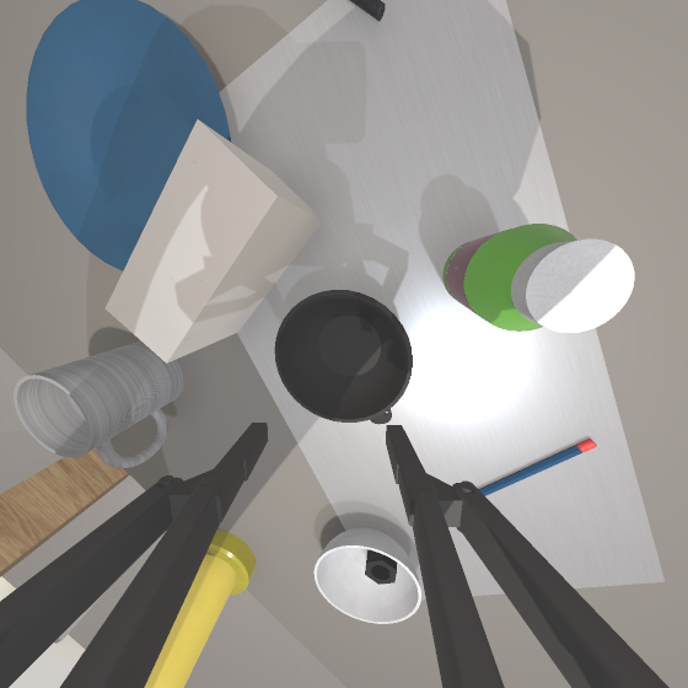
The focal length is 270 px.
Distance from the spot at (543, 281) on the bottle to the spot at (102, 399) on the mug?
About 293 mm.

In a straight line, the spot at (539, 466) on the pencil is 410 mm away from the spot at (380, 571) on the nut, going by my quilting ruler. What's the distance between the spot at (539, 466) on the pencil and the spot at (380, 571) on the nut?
410 mm.

